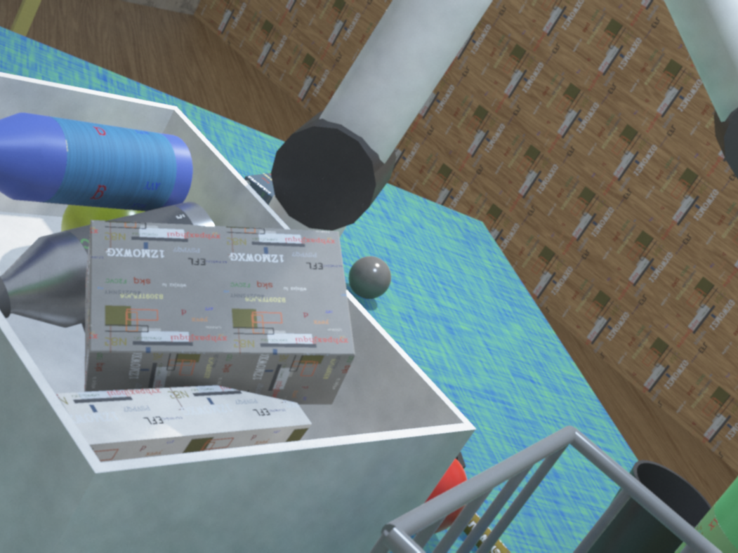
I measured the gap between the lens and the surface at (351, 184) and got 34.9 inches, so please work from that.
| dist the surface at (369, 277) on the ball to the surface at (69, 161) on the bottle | 16.1 inches |
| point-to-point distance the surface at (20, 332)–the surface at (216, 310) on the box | 7.6 inches |
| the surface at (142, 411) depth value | 24.7 inches |
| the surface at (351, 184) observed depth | 34.9 inches |
